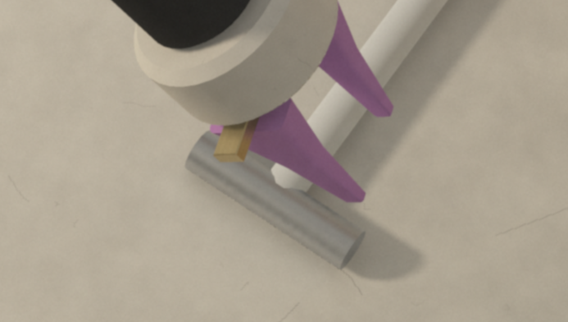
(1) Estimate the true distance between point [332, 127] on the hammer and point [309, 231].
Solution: Approx. 66 millimetres.
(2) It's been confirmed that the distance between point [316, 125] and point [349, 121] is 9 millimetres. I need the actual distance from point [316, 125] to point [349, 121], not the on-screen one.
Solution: 9 millimetres.
